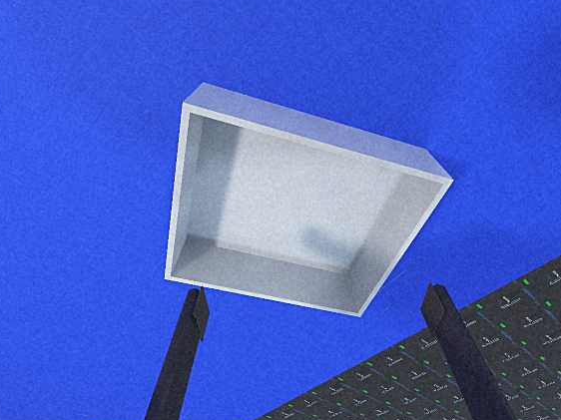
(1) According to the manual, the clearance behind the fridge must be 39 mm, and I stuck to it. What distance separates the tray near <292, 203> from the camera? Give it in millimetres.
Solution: Approx. 219 millimeters
